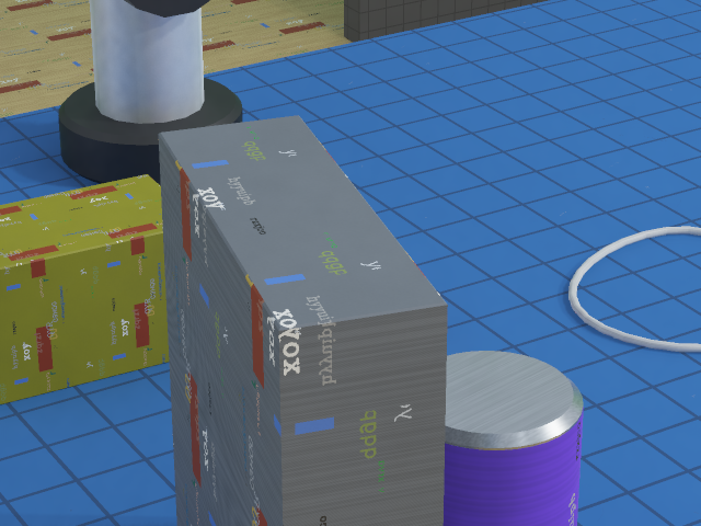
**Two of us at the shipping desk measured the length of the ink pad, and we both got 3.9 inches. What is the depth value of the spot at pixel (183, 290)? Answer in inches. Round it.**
~33 inches.

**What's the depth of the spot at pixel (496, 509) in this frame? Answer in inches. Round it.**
~32 inches.

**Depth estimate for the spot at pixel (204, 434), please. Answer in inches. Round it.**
~33 inches.

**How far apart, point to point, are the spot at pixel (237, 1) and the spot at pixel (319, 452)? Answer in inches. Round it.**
~134 inches.

